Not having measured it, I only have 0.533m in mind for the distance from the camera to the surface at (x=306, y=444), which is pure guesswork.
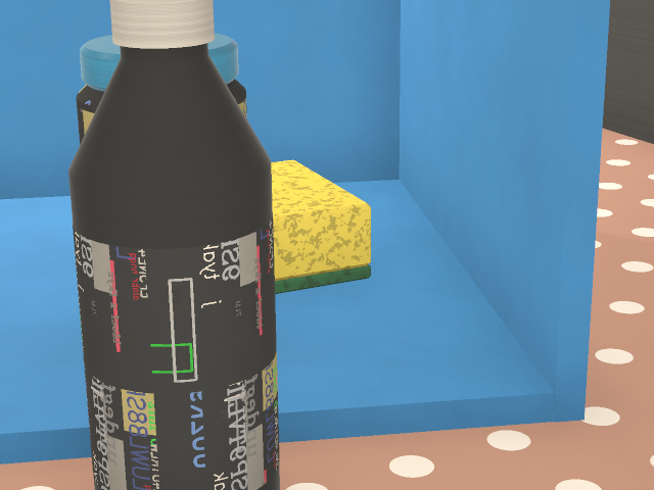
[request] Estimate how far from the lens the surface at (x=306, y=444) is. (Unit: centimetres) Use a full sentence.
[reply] Seen from the camera, the surface at (x=306, y=444) lies at a depth of 45.2 centimeters.
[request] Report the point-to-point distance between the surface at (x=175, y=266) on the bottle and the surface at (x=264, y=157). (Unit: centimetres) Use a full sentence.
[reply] The distance from the surface at (x=175, y=266) on the bottle to the surface at (x=264, y=157) is 4.4 centimeters.
